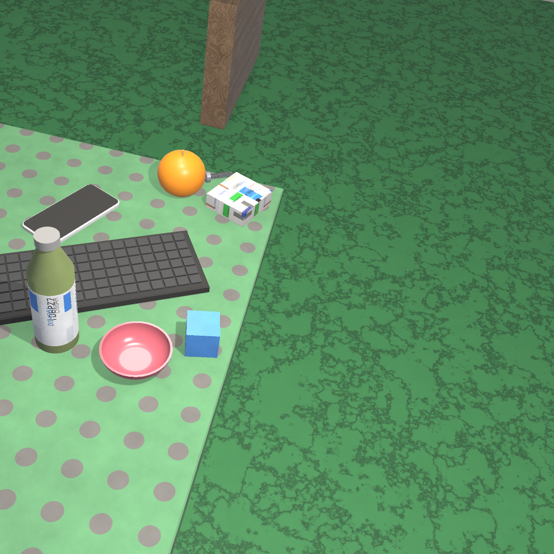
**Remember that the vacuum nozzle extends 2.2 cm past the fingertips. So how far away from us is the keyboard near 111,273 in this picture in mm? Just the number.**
1053

